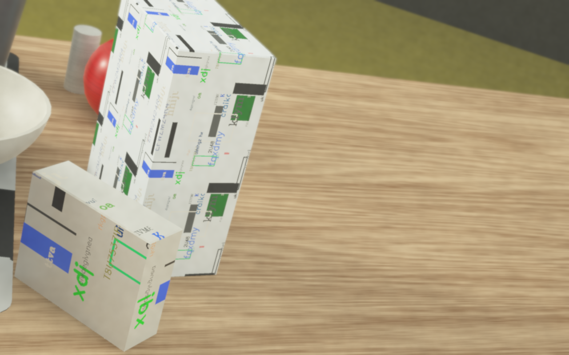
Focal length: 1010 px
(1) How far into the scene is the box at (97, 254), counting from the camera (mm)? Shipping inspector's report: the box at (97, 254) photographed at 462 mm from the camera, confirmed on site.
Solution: 462 millimetres
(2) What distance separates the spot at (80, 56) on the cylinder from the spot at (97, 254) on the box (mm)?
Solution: 274 millimetres
